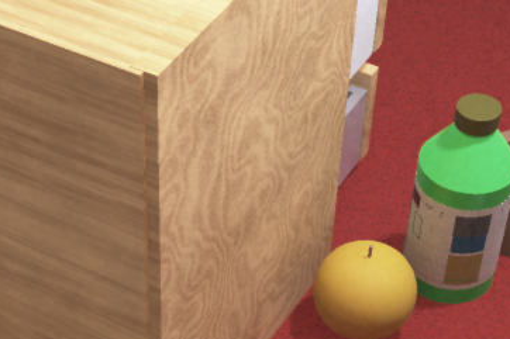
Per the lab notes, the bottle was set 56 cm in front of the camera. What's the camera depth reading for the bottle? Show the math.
Depth ≈ 56.0 cm (given)
So the depth is 56.0 cm.
